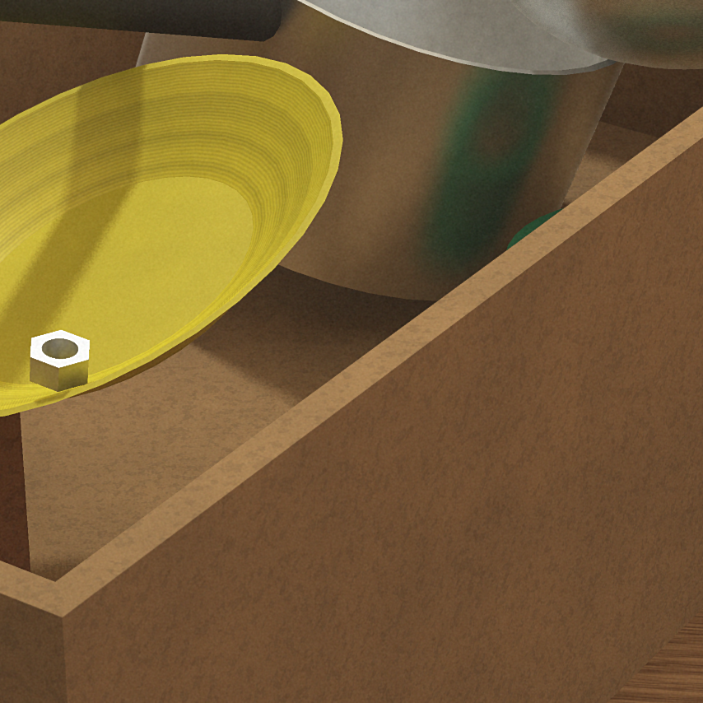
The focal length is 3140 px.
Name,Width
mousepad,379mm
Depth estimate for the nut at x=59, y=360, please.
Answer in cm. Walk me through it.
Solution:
Real size ≈ 1.6 cm
Edges: (31, 359), (88, 362)
Size in the image = √((88 - 31)² + (362 - 359)²) = 57 px
Distance = focal length · real size / size in the image = 3140 · 1.6 / 57 = 88.1 cm
